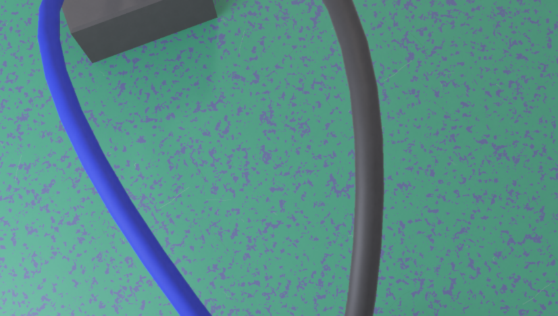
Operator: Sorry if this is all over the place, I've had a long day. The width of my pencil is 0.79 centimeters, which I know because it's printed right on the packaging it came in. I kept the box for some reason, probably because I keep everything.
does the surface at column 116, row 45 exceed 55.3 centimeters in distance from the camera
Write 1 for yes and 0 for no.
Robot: 1
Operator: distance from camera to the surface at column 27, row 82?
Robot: 67.3 centimeters
